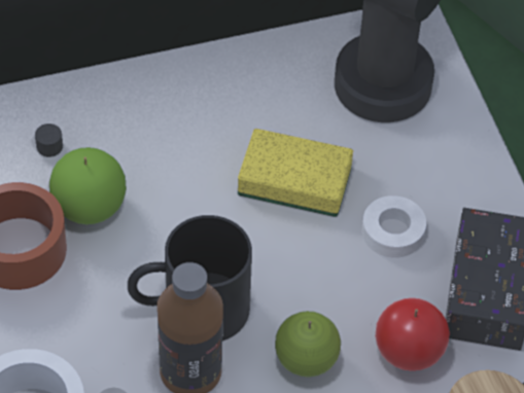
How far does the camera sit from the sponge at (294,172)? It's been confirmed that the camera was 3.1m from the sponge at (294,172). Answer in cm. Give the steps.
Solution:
Depth ≈ 310.0 cm (your figure)
There's nothing to calculate: the depth is 310.0 cm.
